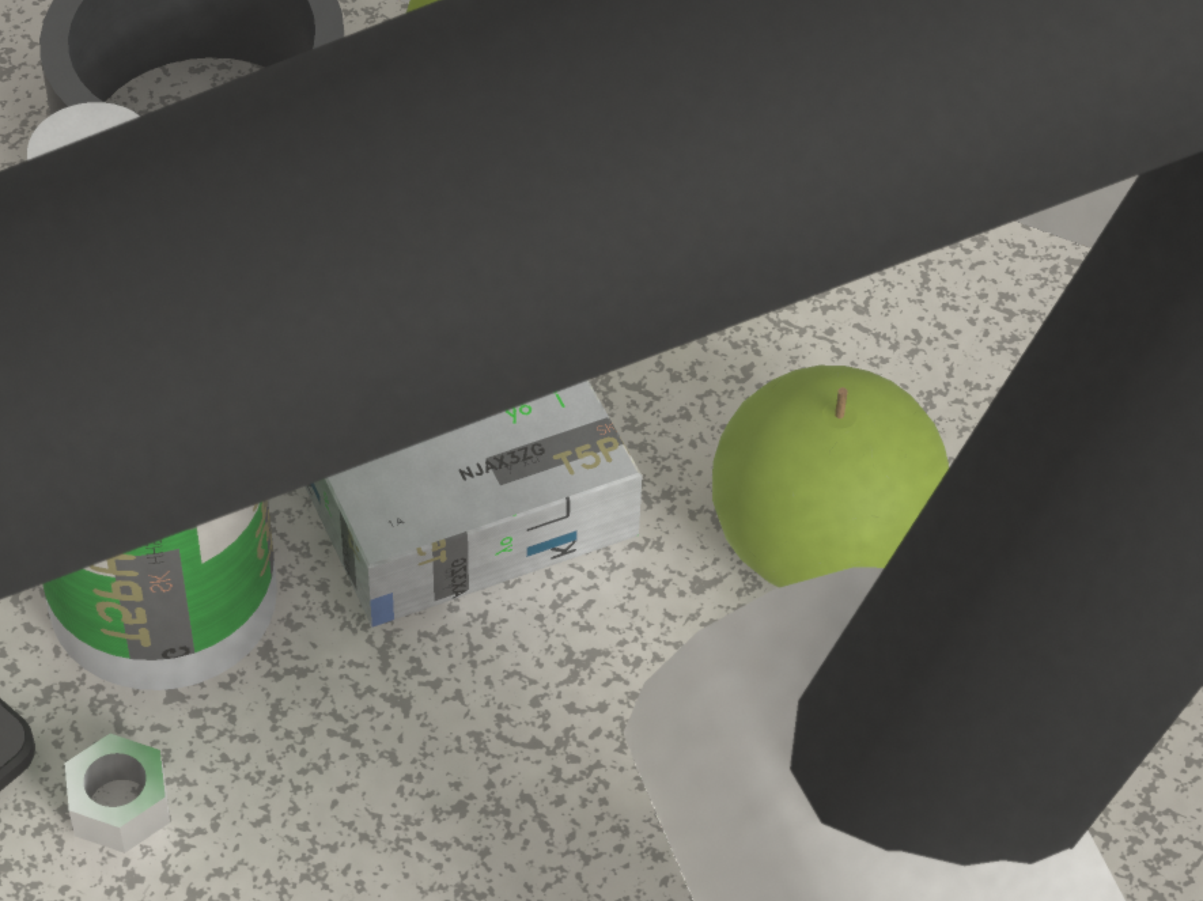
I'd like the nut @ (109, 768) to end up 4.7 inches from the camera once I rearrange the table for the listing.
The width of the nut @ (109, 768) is 1 inch.
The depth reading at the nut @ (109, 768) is 31.8 inches.
